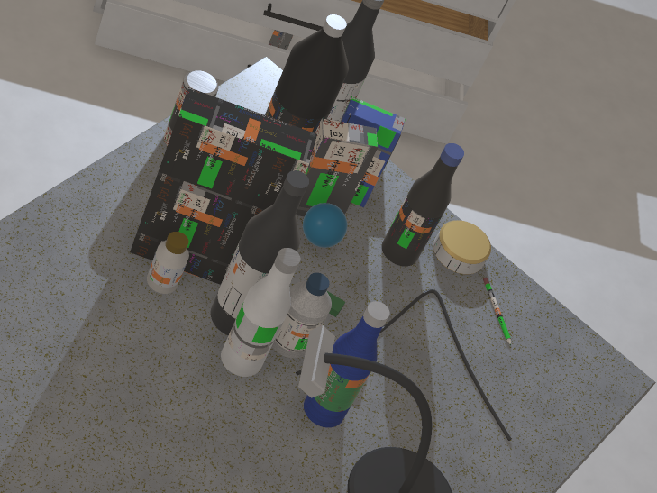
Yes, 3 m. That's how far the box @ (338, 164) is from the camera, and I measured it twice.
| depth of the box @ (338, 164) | 3 m |
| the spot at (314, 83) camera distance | 2.9 m |
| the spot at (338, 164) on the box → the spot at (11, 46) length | 1.6 m |
